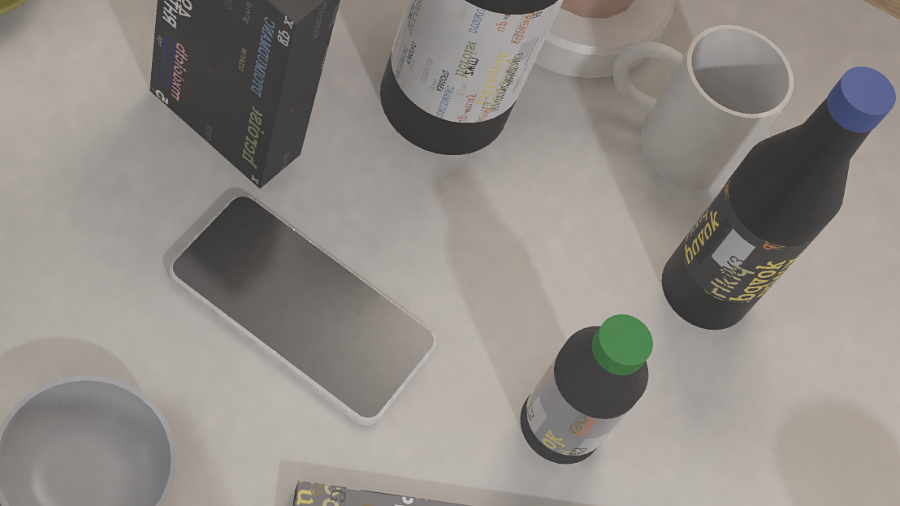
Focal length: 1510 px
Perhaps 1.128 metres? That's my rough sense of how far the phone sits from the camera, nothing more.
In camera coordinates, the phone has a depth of 0.909 metres.
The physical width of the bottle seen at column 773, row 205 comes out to 0.058 metres.
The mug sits 0.959 metres from the camera.
